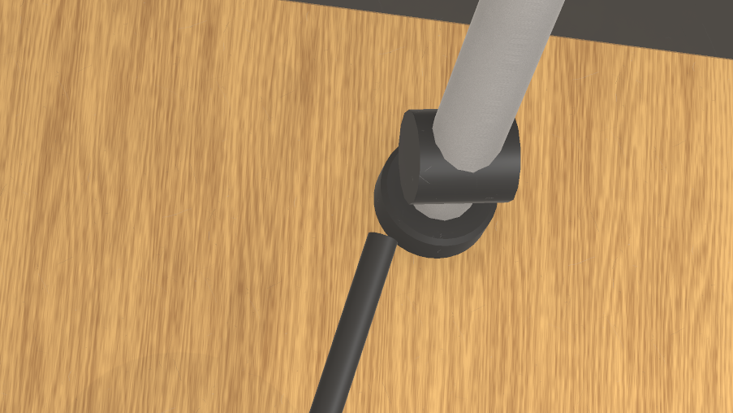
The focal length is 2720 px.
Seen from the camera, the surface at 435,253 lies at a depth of 203 cm.
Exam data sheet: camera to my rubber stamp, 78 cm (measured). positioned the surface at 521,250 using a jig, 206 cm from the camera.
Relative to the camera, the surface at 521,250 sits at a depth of 206 cm.
